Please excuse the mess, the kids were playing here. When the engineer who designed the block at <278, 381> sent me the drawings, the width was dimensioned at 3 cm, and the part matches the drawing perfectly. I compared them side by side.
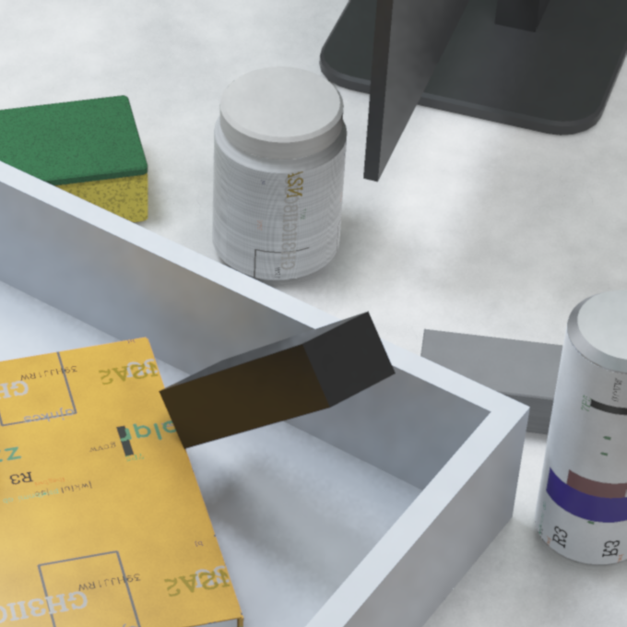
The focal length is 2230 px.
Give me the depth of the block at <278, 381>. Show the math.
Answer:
True size = 3.0 cm (from the question)
Edges: (265, 346), (289, 419)
Size in pixels = √((289 − 265)² + (419 − 346)²) = 77 px
Distance = focal length × true size / size in pixels = 2230 × 3.0 / 77 = 86.9 cm
